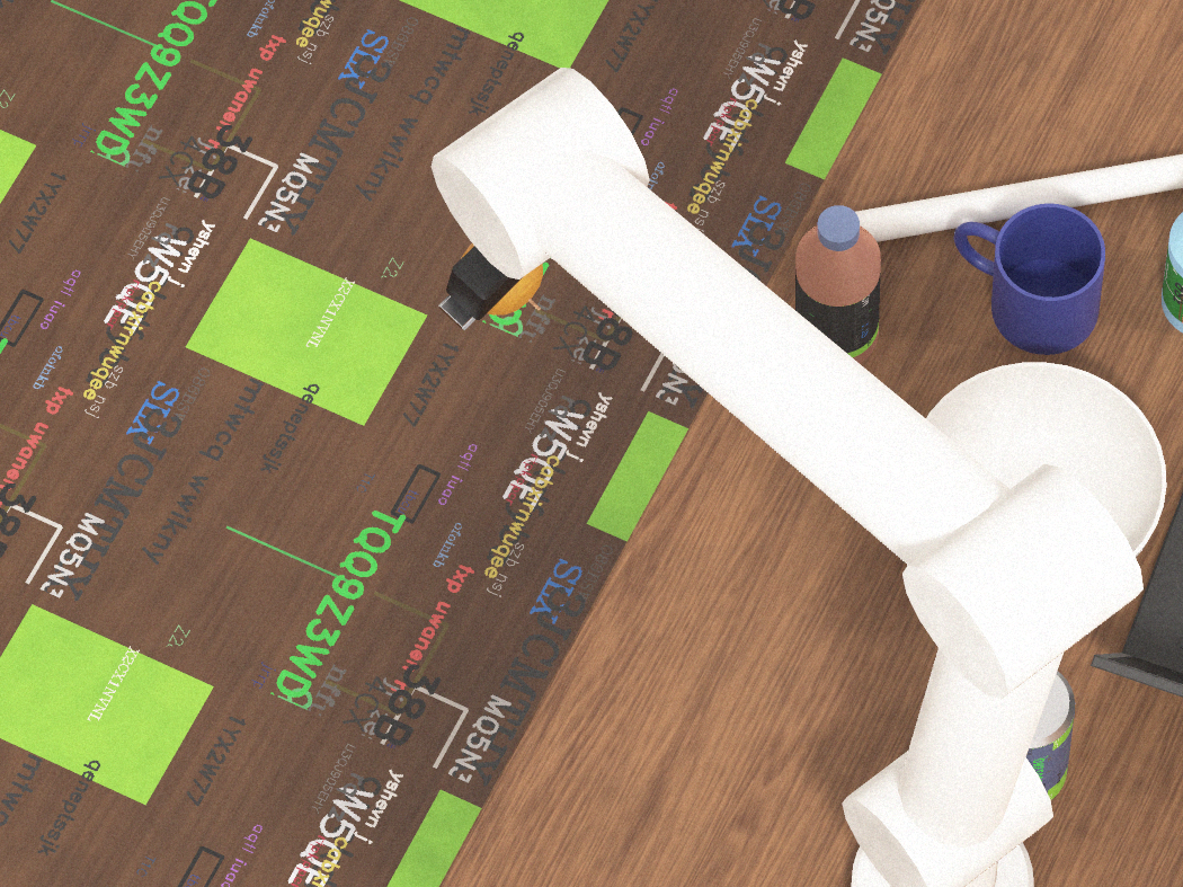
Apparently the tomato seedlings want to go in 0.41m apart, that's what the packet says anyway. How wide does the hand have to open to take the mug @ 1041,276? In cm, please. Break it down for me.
Depth ~ 380.7 cm
Edge pixels: (991, 299), (1103, 243)
Size in pixels = sqrt((1103 - 991)**2 + (299 - 243)**2) = 125 px
Focal length ~ 5220 px
True size = depth * size in pixels / focal length = 380.7 * 125 / 5220 = 9.1 cm
